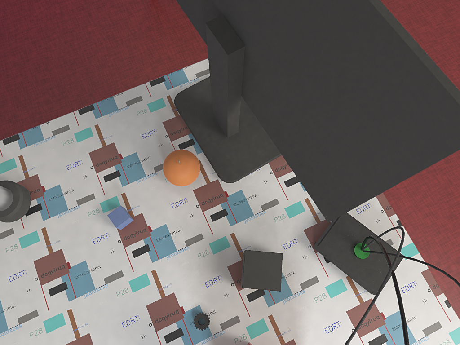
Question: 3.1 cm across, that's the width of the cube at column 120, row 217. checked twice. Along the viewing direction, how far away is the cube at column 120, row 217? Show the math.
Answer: Physical size ≈ 3.1 cm, as given
Edge pixels: (113, 223), (127, 212)
Apparent size = √((127 - 113)² + (223 - 212)²) = 18 px
Focal length ≈ 360 px
Distance from the camera = focal length × physical size / apparent size = 360 × 3.1 / 18 = 62.0 cm
